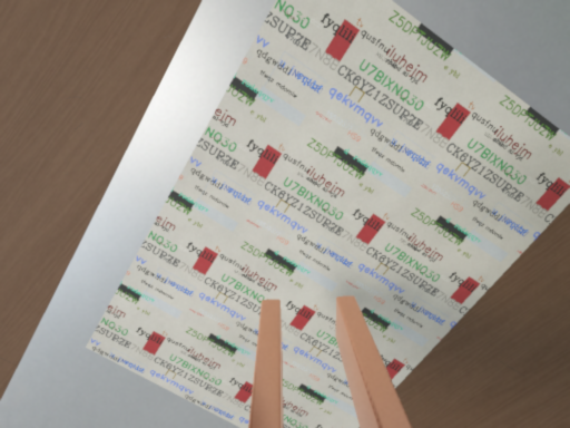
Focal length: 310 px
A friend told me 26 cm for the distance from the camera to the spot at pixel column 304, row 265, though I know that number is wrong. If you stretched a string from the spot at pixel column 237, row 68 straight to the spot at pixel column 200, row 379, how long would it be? A string stretched from the spot at pixel column 237, row 68 to the spot at pixel column 200, row 379 would measure 21.9 cm.
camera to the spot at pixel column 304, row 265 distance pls The range from the camera to the spot at pixel column 304, row 265 is 20.7 cm.
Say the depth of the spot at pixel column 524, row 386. The spot at pixel column 524, row 386 sits 22.9 cm from the camera.
